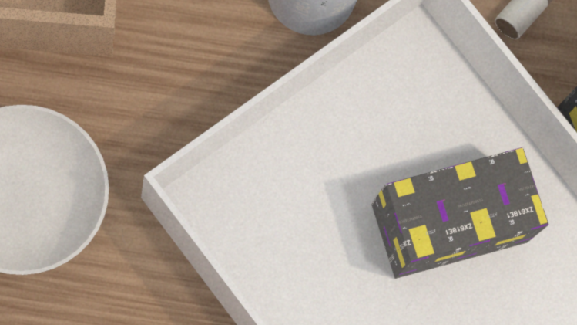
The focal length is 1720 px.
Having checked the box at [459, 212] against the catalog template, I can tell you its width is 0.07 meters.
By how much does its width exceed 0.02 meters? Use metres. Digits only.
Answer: 0.05
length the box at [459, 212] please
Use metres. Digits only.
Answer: 0.12
